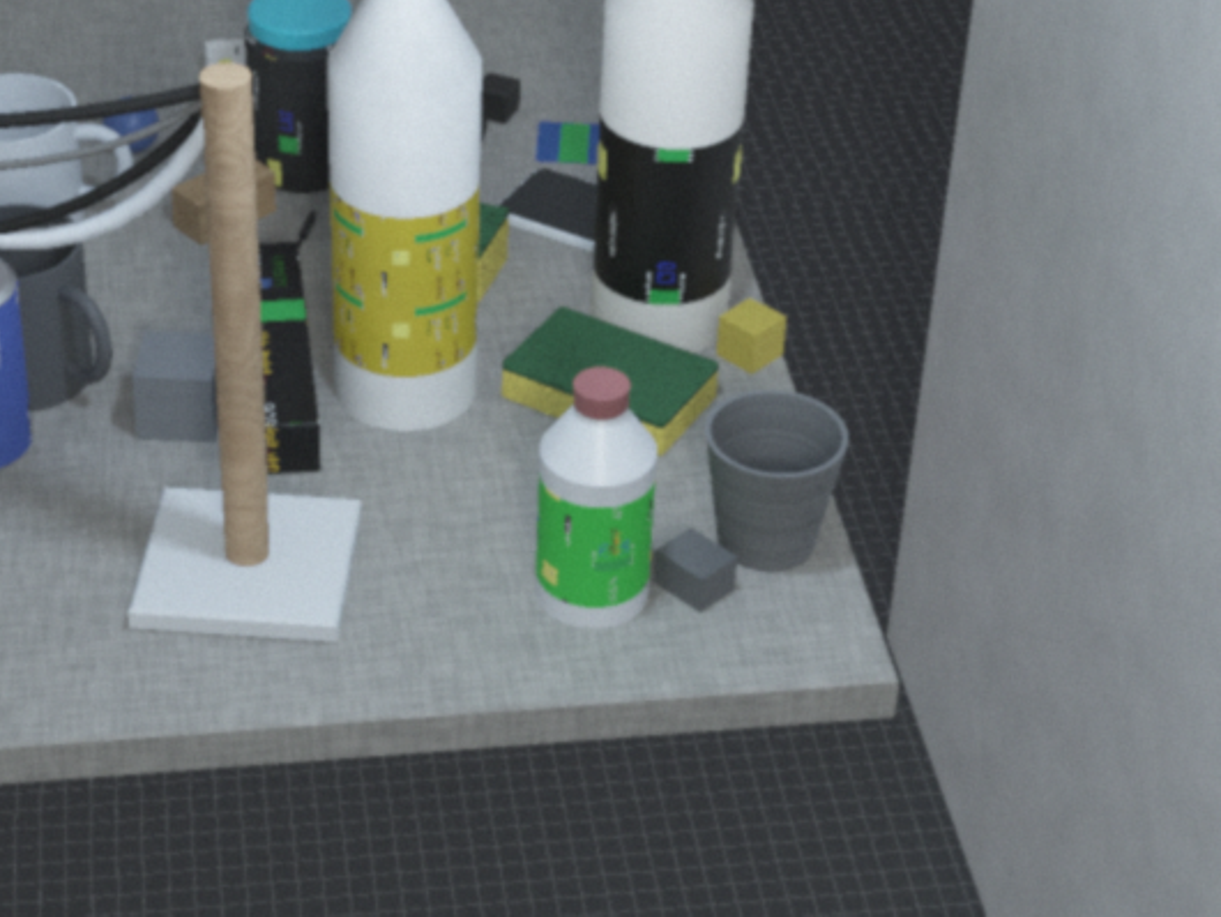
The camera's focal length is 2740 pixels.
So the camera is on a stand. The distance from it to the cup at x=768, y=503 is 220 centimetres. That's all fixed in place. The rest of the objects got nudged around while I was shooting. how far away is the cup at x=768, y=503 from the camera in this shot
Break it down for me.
Distance = 220.0 cm, as given
Answer: 220.0 cm
